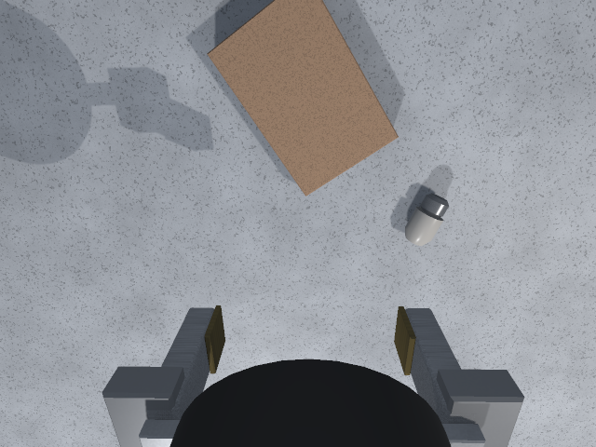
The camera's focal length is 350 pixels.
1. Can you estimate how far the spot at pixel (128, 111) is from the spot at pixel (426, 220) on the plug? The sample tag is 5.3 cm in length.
22.9 cm
